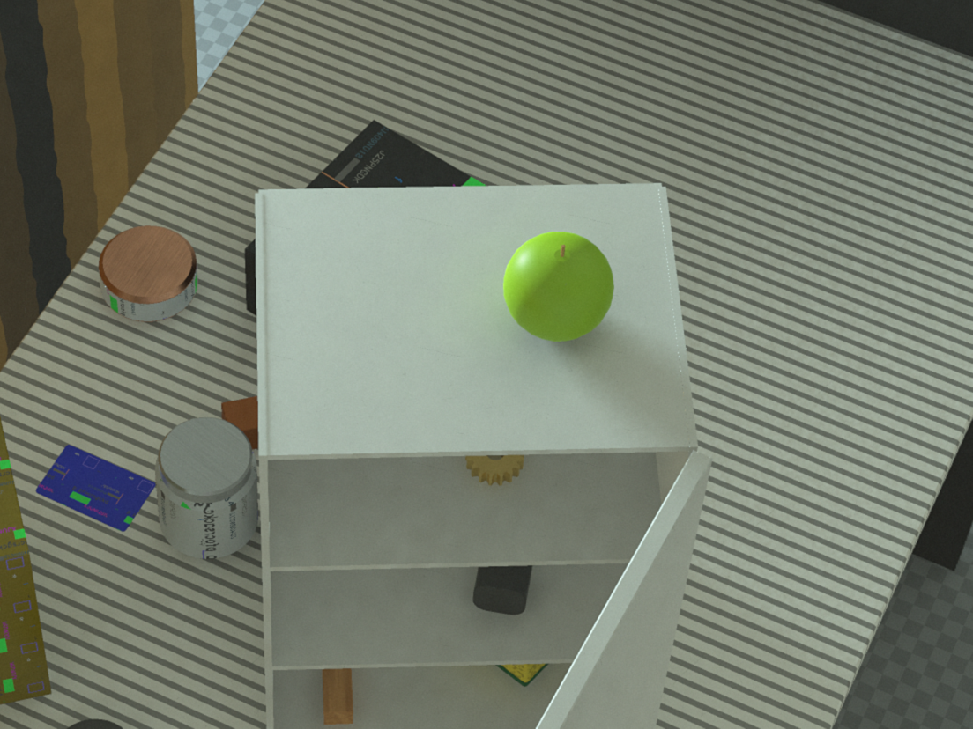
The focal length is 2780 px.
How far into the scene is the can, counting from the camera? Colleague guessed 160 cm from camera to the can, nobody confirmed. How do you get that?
True span ≈ 8.3 cm
Edges: (100, 276), (196, 270)
Span in the image = √((196 - 100)² + (276 - 270)²) = 96 px
Depth = focal length · true span / span in the image = 2780 · 8.3 / 96 = 240.4 cm
